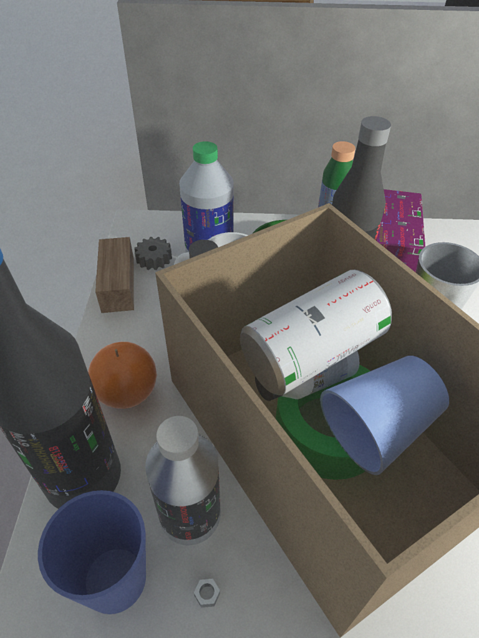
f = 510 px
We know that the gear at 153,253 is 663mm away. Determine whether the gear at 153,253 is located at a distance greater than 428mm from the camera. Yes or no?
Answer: Yes.
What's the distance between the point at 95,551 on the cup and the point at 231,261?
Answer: 272mm.
